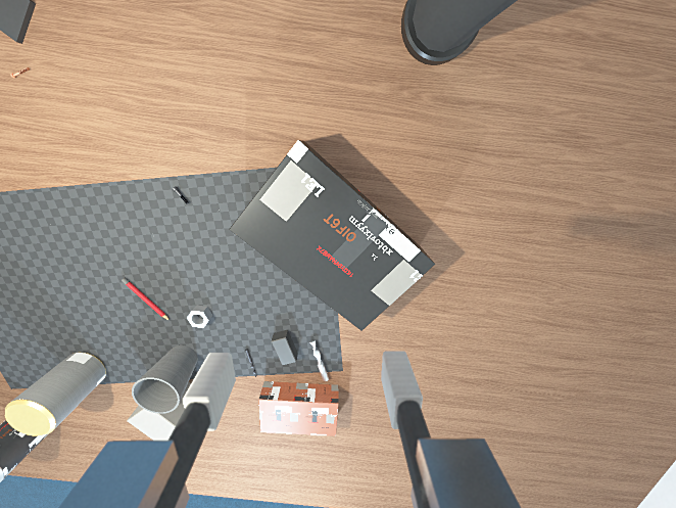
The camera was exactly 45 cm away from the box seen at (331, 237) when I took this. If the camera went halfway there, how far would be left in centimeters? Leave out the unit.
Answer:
22.5
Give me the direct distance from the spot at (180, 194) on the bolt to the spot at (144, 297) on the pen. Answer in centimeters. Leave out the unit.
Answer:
24.7
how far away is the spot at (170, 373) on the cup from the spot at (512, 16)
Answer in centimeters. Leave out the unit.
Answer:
85.6
